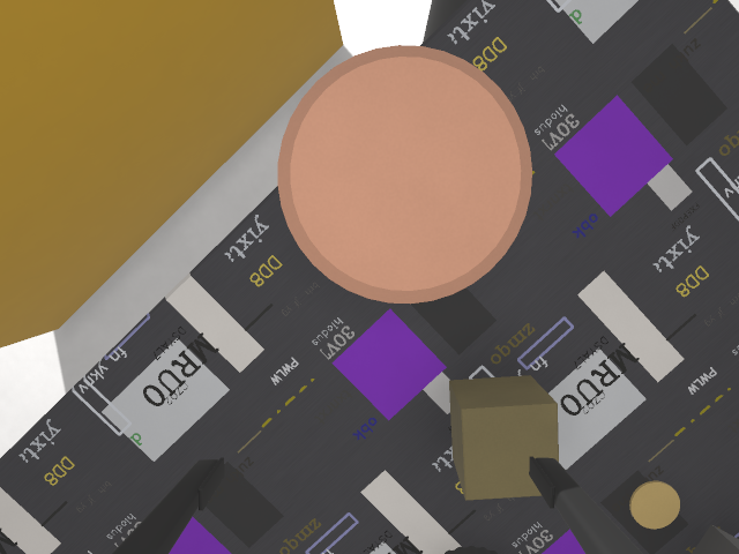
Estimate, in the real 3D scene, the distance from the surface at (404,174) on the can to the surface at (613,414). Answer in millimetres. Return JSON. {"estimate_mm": 199}
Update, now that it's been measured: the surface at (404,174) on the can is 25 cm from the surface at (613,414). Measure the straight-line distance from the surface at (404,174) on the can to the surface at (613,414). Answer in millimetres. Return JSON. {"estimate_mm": 250}
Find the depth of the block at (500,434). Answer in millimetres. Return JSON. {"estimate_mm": 273}
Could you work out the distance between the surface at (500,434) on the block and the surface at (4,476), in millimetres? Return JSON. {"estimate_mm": 317}
